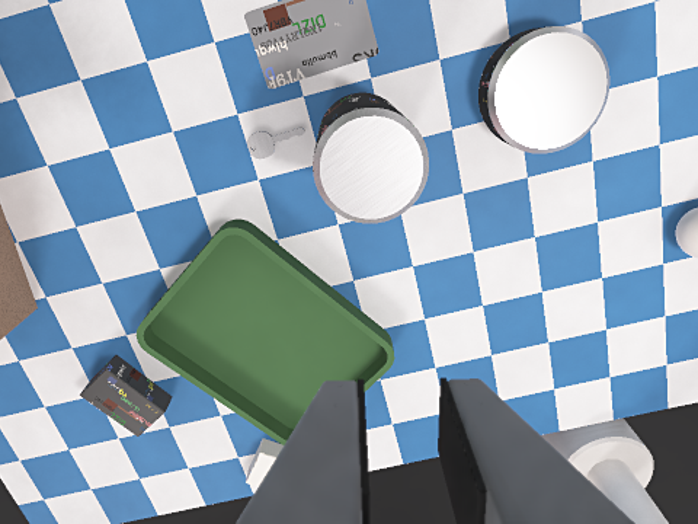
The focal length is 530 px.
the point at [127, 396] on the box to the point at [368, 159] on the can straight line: 31.9cm
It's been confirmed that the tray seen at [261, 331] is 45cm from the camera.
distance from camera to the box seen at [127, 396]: 44.7cm
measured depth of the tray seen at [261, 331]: 45cm
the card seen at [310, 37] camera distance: 36.8cm
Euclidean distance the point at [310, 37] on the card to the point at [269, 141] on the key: 7.8cm
